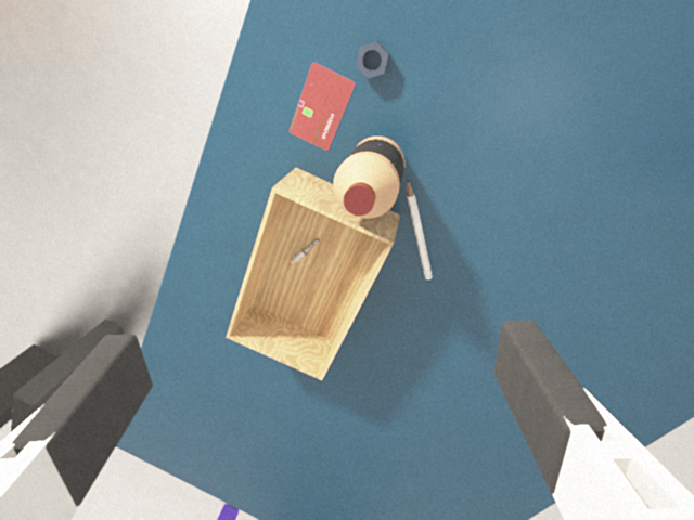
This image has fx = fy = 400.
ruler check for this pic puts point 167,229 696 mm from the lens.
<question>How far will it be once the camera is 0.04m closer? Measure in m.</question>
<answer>0.656m</answer>
